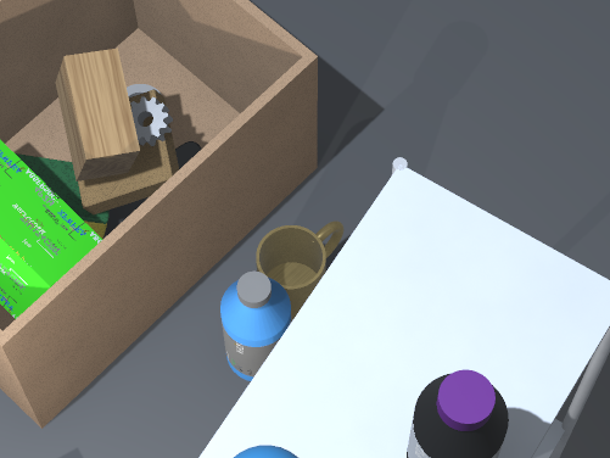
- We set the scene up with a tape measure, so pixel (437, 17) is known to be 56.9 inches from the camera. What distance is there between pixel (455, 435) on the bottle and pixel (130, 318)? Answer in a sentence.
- A string stretched from pixel (455, 435) on the bottle to pixel (130, 318) would measure 23.2 inches.
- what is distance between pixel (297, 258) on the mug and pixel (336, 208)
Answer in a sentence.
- The distance from pixel (297, 258) on the mug to pixel (336, 208) is 2.4 inches.
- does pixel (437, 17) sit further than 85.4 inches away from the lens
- No
